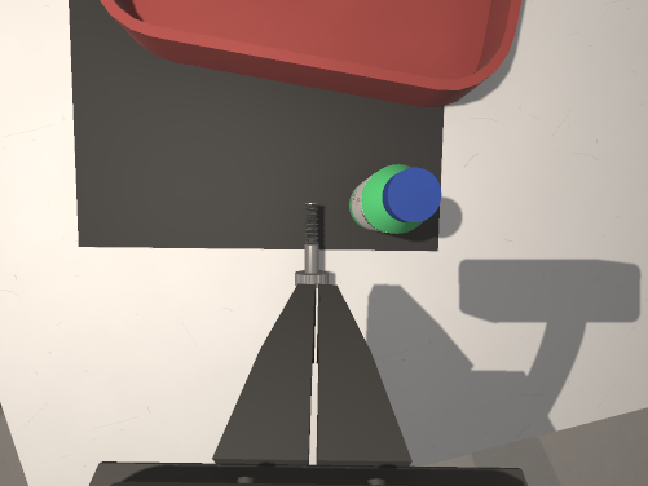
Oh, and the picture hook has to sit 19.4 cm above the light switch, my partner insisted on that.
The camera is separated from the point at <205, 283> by 27.1 cm.
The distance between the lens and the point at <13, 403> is 27.1 cm.
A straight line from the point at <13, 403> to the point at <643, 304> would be 58.5 cm long.
